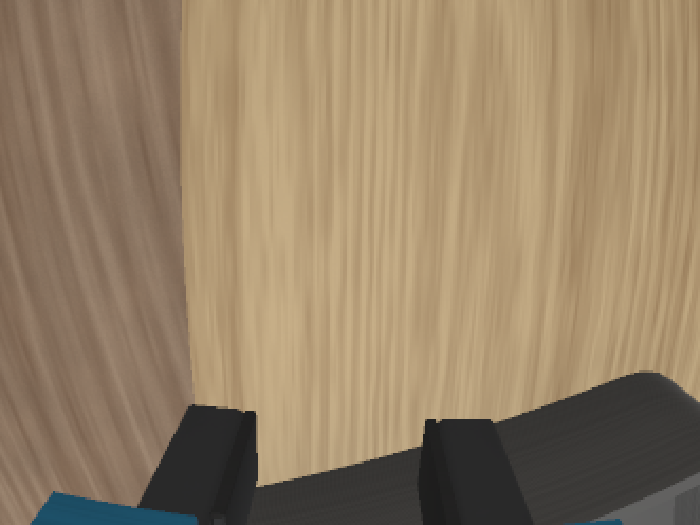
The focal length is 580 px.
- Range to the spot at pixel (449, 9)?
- about 16.3 cm
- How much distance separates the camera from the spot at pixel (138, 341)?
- about 18.6 cm
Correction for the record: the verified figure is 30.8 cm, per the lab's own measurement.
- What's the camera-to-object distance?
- 30.8 cm
